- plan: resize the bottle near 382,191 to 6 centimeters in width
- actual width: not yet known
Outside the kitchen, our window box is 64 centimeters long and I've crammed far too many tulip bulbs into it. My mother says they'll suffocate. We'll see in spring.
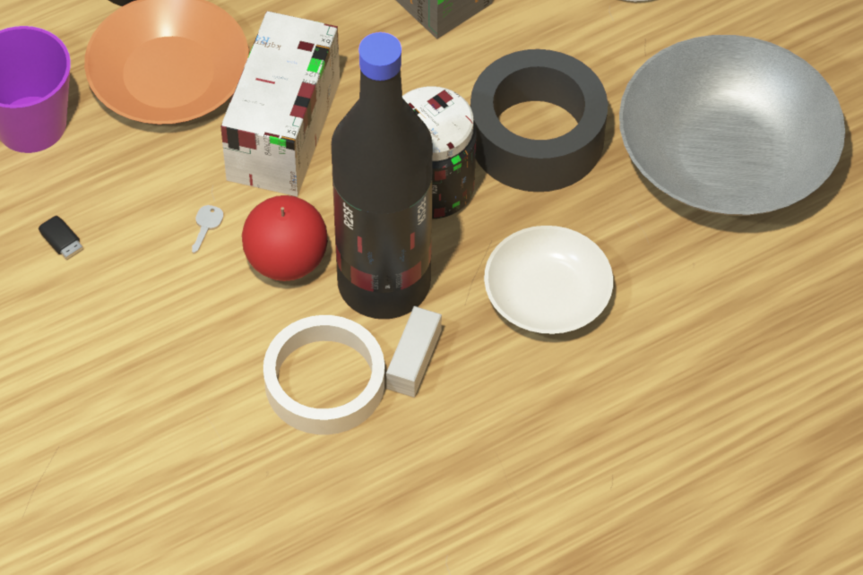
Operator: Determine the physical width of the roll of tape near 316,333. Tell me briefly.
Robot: Somewhere near 9 centimeters.
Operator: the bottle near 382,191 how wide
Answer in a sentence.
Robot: It's about 7 centimeters across.
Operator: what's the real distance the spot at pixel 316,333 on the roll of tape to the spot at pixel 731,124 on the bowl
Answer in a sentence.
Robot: The distance is about 40 centimeters.
